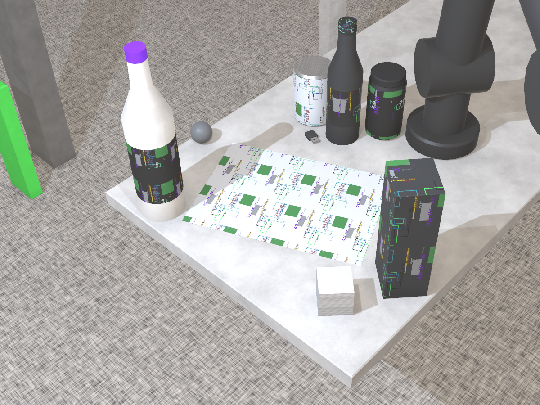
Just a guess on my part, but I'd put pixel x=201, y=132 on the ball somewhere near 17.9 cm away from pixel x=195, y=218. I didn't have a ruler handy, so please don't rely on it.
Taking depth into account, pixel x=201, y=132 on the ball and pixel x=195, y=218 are 18.6 cm apart.
